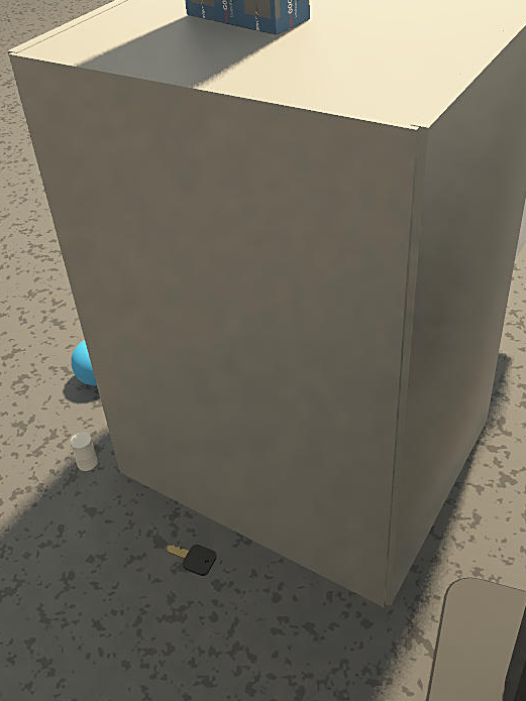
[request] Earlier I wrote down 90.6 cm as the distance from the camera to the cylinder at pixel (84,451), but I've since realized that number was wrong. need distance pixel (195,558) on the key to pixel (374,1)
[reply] About 50 cm.
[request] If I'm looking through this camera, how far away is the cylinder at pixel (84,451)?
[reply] About 79 cm.
